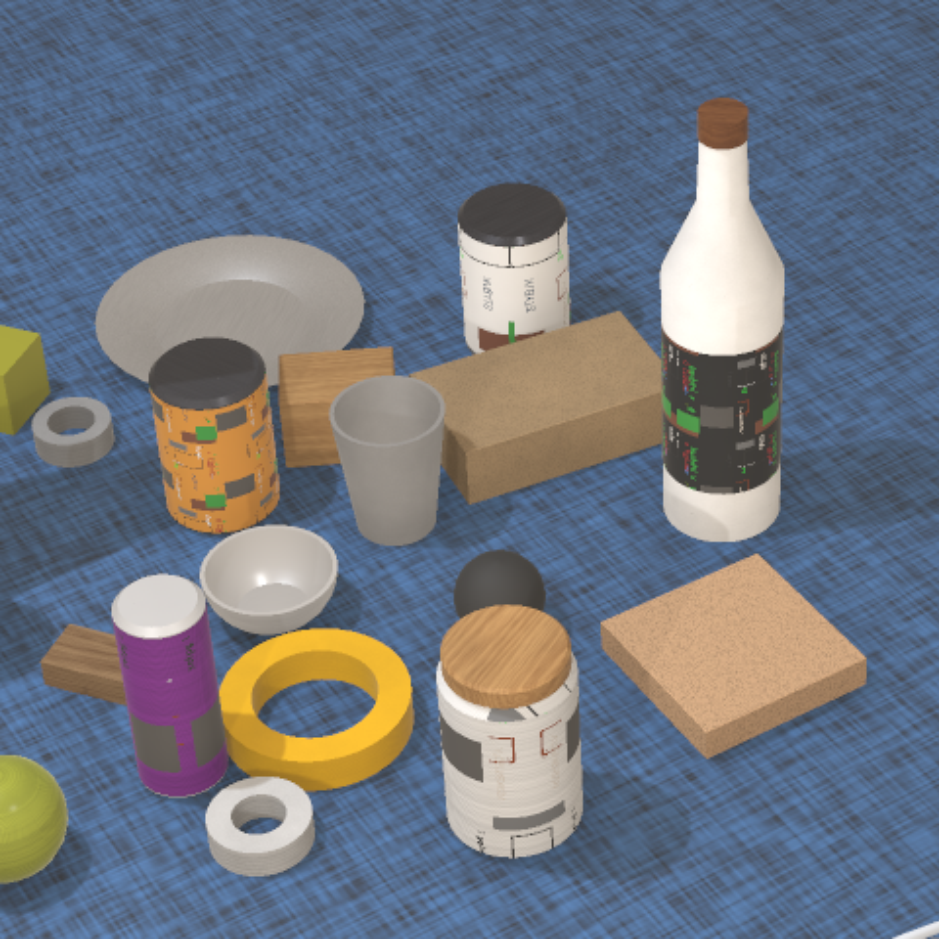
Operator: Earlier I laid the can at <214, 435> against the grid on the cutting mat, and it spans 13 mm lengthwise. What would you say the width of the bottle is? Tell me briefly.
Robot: Close to 7 cm.
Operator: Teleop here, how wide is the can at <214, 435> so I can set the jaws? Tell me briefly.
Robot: Somewhere near 7 cm.
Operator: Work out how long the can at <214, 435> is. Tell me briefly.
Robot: 13 mm can't be right. It looks like about 13 cm.
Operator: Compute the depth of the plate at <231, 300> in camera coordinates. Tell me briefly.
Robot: Close to 212 cm.
